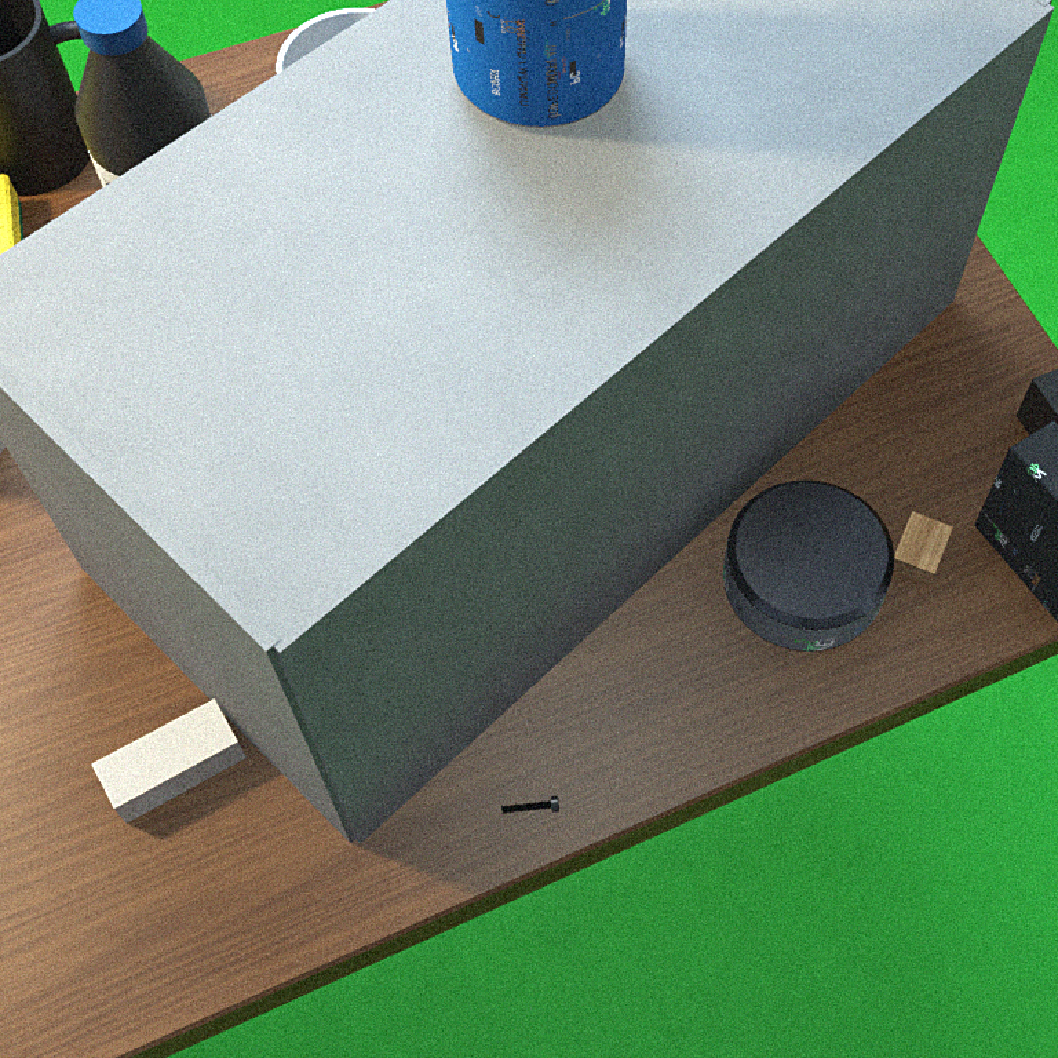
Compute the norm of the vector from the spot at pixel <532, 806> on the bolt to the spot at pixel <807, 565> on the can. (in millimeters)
180 millimeters

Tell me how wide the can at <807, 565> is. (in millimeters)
84 millimeters

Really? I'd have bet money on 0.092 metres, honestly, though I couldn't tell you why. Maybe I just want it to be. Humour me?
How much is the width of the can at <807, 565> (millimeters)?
84 millimeters

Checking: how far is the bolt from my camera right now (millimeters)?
743 millimeters

